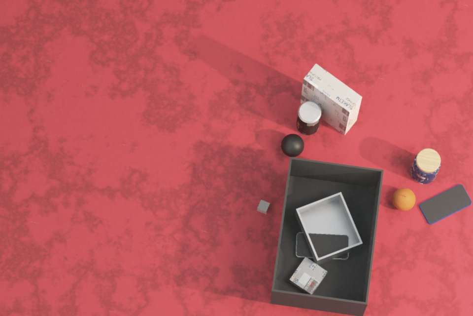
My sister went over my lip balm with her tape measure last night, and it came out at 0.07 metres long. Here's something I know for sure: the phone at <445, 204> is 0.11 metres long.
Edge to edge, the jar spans 0.06 metres.
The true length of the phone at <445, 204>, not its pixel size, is 0.11 metres.
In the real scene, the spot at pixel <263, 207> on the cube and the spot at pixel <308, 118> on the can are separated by 0.22 metres, point to point.
